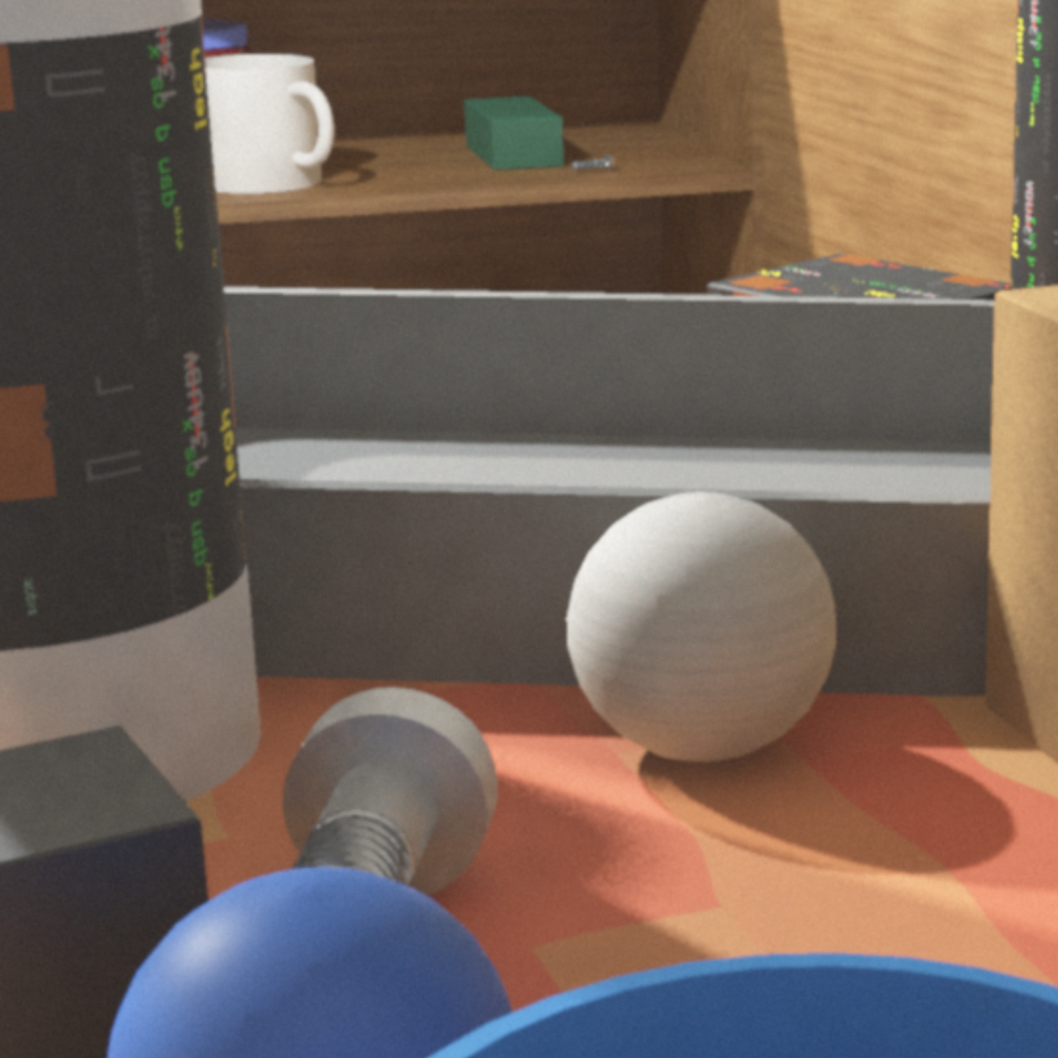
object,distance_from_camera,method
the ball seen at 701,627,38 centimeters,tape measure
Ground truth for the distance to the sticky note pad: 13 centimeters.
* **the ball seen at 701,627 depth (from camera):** 38 centimeters
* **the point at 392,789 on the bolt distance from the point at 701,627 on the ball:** 6.2 centimeters
